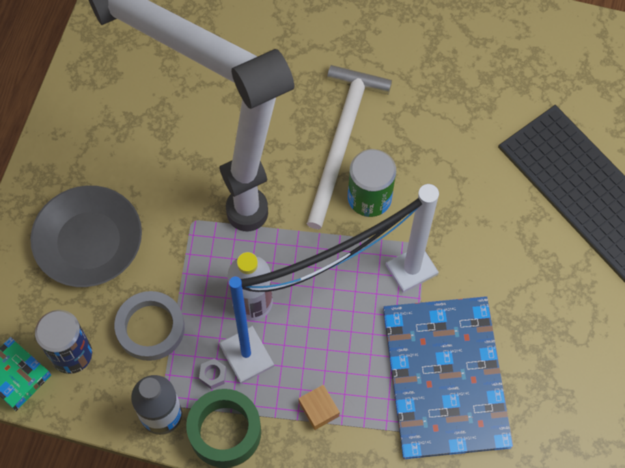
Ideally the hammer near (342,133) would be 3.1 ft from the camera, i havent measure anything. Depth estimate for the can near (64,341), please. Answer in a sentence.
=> The can near (64,341) sits 5.7 ft from the camera.
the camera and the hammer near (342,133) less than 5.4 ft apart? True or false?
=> False
